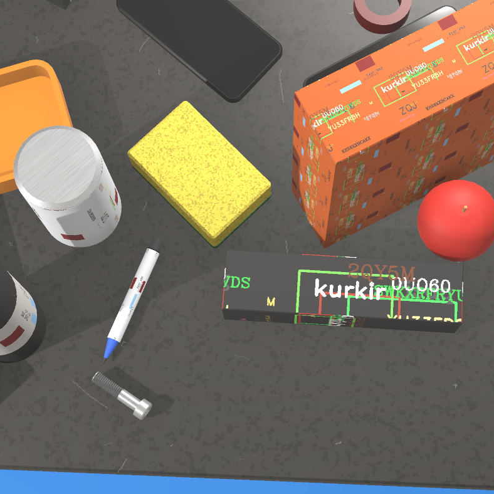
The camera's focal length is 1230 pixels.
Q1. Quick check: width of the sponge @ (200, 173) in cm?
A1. About 7 cm

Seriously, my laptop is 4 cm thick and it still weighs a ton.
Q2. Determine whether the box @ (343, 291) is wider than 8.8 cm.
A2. No

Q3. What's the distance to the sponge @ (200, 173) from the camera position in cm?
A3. About 99.9 cm

